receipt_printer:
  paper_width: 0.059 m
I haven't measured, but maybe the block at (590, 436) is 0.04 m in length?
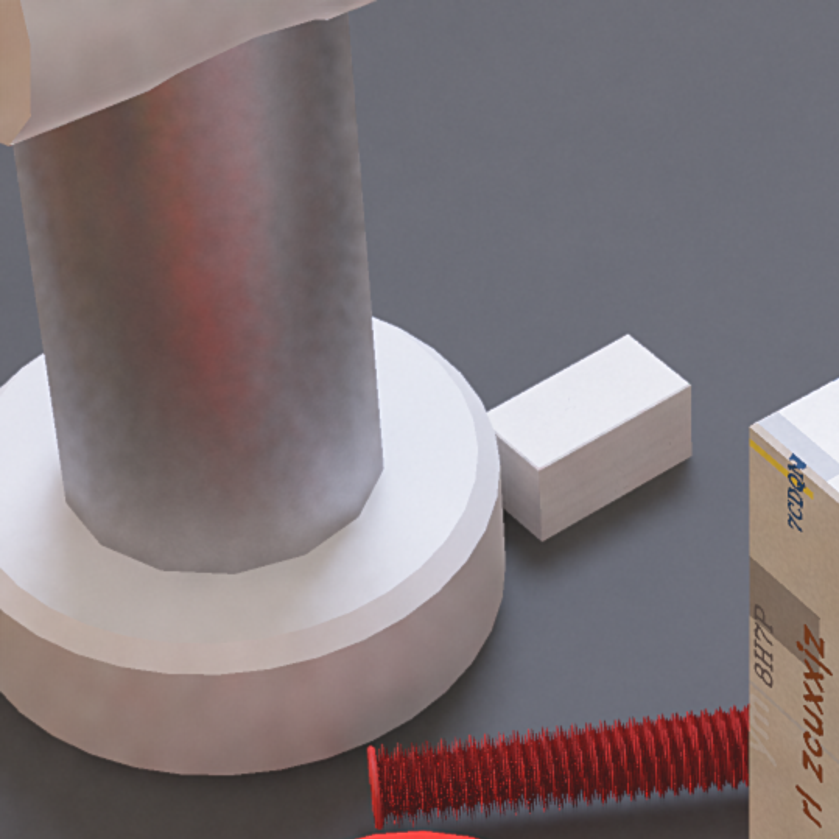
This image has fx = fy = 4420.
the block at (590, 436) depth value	0.866 m
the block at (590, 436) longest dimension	0.041 m
